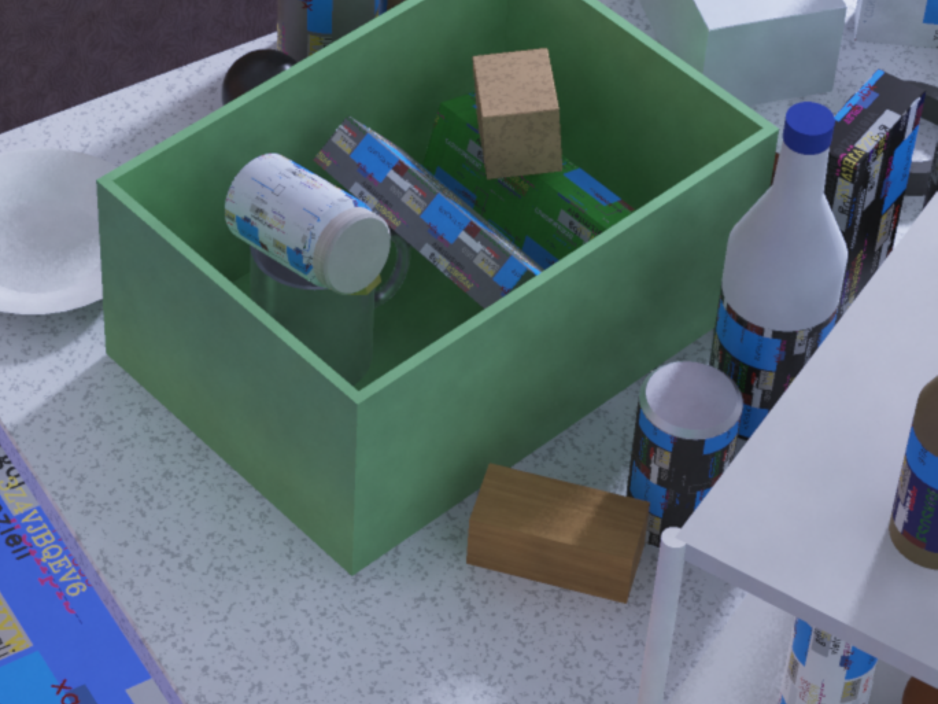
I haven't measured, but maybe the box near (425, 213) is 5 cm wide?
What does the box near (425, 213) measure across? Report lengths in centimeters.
I'd put it at 4 cm.
